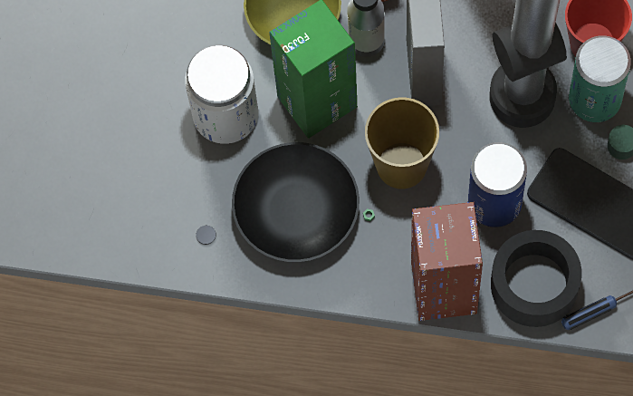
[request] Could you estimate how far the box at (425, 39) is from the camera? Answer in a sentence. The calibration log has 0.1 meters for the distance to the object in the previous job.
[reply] I'd say 2.63 meters.
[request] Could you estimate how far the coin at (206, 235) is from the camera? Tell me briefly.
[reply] Approximately 2.74 meters.
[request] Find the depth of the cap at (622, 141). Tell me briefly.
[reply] Depth: 2.74 meters.
